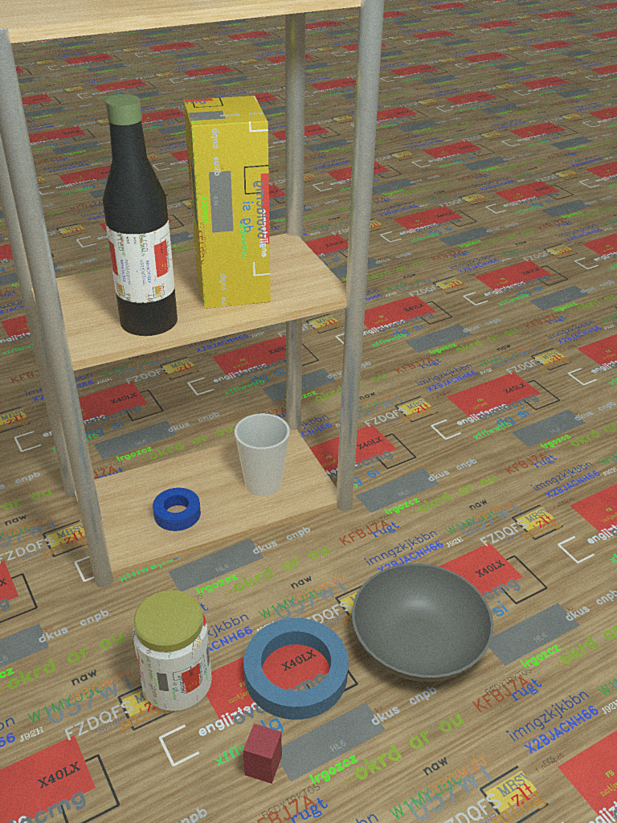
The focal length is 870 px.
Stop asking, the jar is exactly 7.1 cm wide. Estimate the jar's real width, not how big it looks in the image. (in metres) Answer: 0.071
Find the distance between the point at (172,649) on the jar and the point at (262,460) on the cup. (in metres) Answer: 0.314
